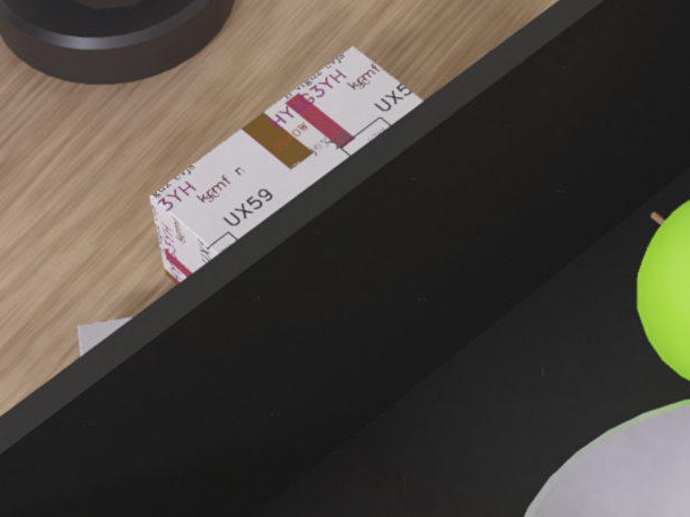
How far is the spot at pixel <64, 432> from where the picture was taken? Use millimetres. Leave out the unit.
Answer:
976
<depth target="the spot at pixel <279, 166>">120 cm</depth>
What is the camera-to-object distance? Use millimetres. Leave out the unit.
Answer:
1200
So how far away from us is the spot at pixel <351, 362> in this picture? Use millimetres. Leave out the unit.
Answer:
1139
